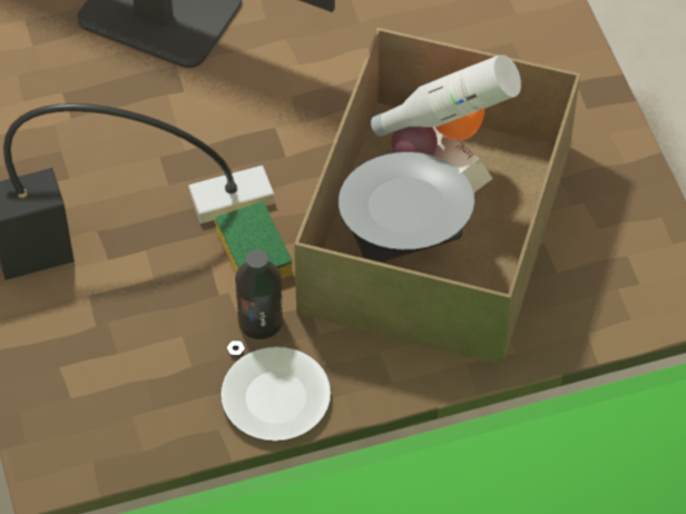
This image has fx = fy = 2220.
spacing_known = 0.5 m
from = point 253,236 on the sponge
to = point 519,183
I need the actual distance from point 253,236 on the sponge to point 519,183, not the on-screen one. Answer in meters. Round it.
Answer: It's 0.5 m.
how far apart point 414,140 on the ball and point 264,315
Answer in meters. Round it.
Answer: 0.4 m
